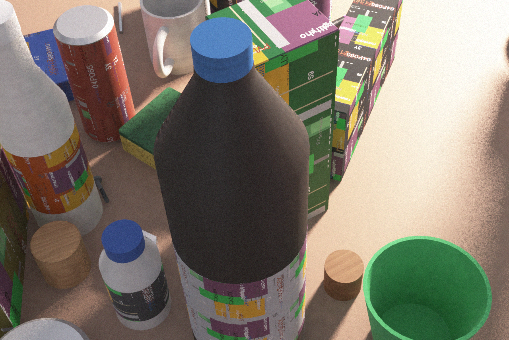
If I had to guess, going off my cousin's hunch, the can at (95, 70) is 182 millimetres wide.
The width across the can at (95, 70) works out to 51 millimetres.
